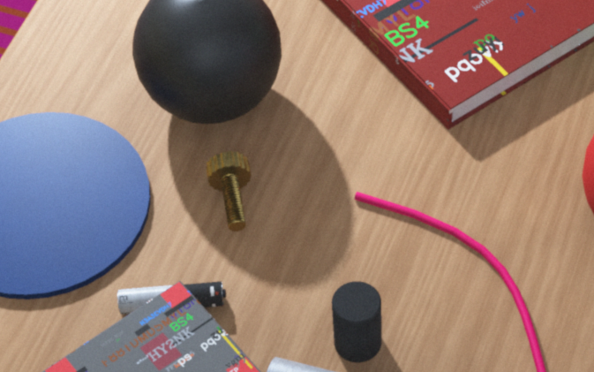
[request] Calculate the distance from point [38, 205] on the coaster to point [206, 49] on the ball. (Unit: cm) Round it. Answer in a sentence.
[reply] I'd say 10 cm.
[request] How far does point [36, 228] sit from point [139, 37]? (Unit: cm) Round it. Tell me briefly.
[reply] Just about 10 cm.
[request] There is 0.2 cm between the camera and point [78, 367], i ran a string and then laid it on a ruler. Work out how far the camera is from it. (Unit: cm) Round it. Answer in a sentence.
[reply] About 57 cm, going by the photo. Is 0.2 cm a typo?
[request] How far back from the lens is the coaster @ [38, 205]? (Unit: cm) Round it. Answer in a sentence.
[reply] That's 69 cm.
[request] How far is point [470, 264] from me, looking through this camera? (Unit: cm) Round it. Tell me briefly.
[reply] Roughly 67 cm from the viewpoint.
